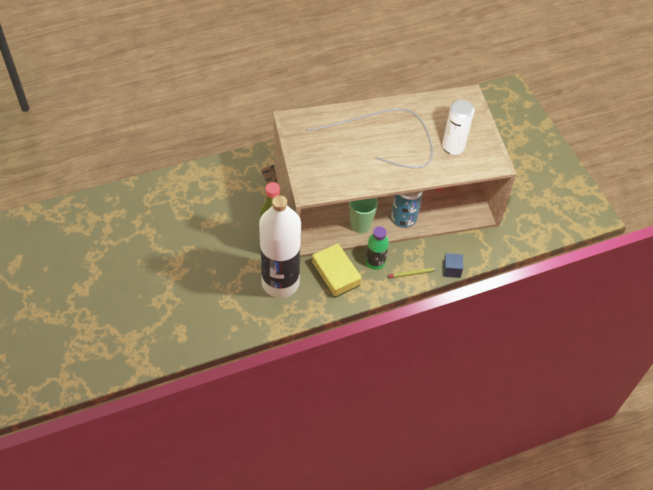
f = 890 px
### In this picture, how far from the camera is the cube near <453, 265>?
About 6.8 ft.

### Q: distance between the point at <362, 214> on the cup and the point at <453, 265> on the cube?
About 0.8 ft.

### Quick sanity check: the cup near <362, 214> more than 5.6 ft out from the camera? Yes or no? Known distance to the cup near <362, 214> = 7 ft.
Yes.

